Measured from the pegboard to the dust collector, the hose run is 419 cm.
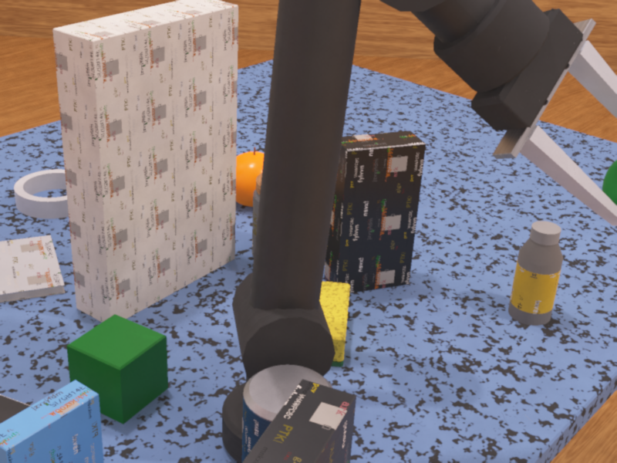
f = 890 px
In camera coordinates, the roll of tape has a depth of 110 cm.
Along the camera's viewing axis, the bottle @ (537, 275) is 92 cm out.
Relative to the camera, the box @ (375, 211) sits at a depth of 95 cm.
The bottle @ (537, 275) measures 4 cm across.
